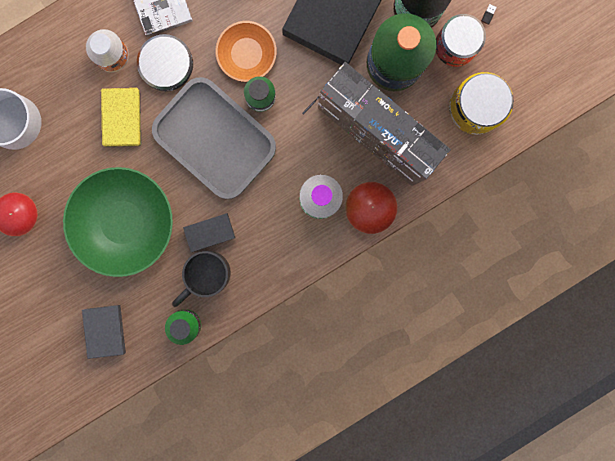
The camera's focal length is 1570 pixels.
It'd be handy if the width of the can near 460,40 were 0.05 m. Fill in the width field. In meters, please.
It measures about 0.06 m.
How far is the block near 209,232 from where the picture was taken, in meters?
It's 2.4 m away.
